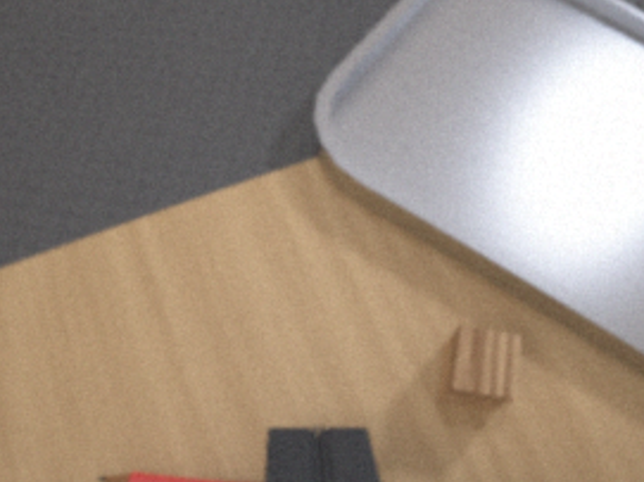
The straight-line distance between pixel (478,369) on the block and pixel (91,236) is 13.6 cm.
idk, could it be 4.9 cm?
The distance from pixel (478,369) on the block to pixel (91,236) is 13.6 cm.
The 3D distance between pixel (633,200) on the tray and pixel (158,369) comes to 18.6 cm.
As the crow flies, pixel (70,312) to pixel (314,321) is 8.1 cm.
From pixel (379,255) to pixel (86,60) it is 15.5 cm.
